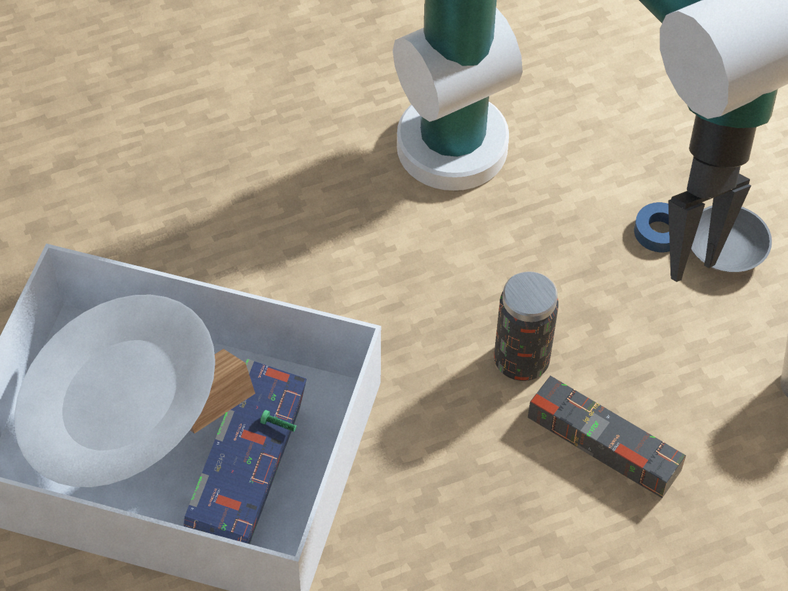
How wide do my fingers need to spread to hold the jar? Around 0.06 metres across.
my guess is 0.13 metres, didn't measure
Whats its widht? I'd put it at 0.06 metres.
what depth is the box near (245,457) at Close to 1.9 metres.
